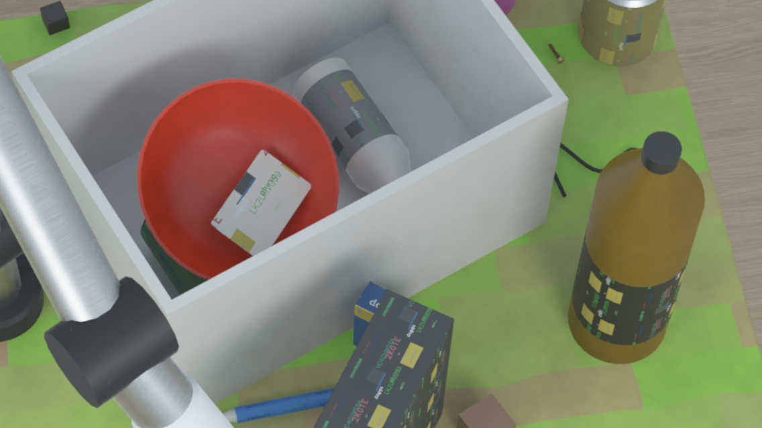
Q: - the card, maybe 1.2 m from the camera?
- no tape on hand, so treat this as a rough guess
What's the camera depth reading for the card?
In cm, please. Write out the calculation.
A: True span ≈ 5.4 cm
Edge pixels: (235, 187), (286, 222)
Span in the image = sqrt((286 - 235)^2 + (222 - 187)^2) = 62 px
Focal length ≈ 2500 px
Distance = focal length * true span / span in the image = 2500 * 5.4 / 62 = 217.7 cm
